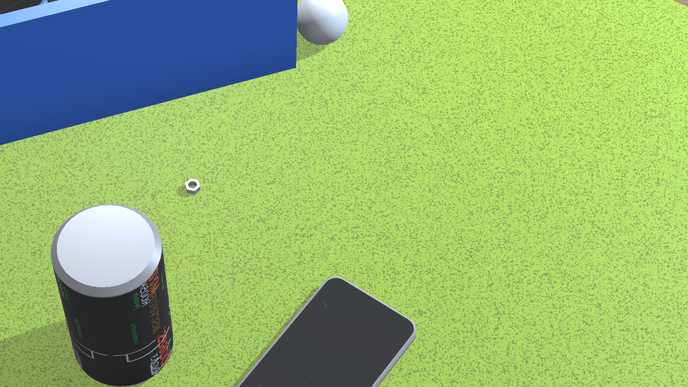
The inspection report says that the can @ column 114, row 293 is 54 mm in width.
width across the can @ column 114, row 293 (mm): 54
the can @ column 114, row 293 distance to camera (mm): 687
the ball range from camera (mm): 875
